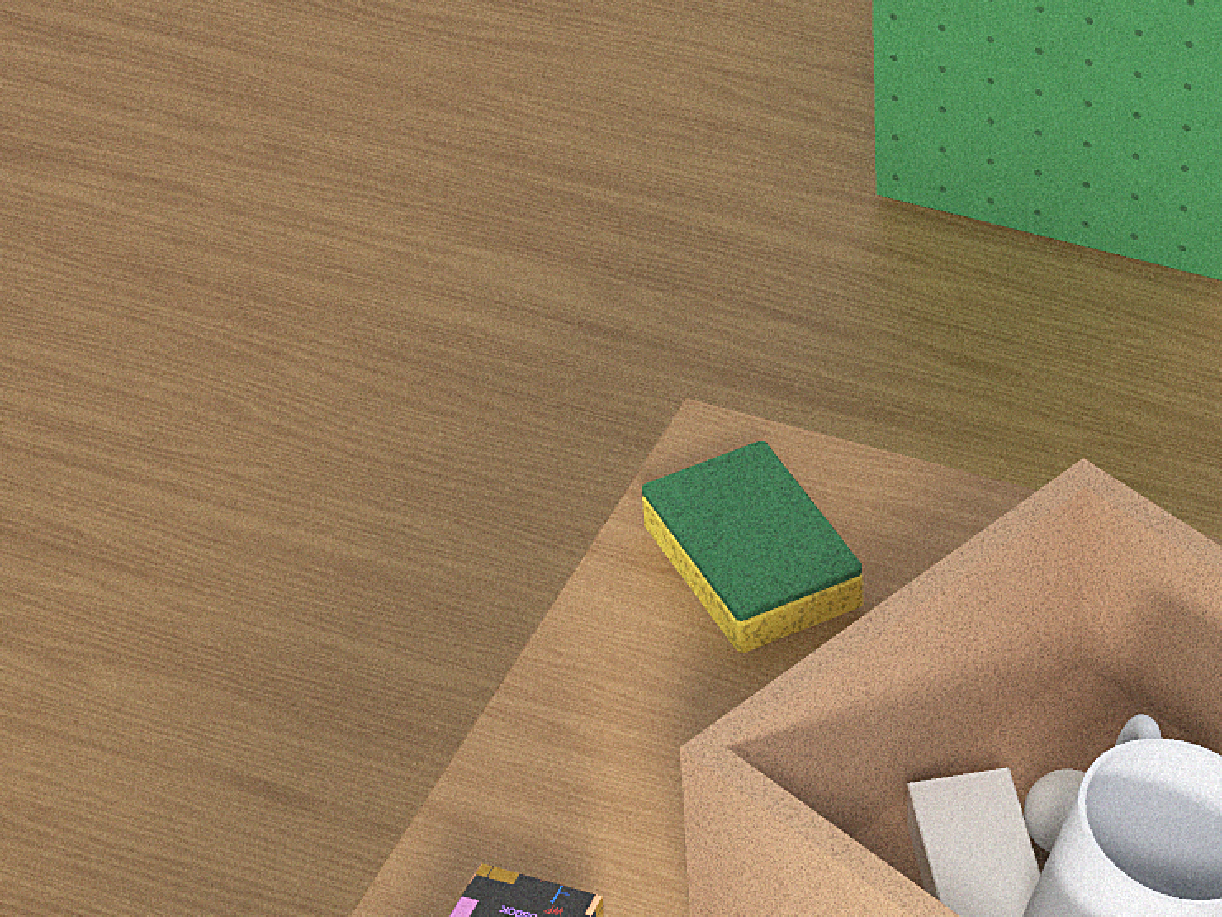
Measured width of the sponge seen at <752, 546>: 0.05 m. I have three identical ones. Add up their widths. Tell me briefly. Going by the figure you gave, it's 0.15 m.
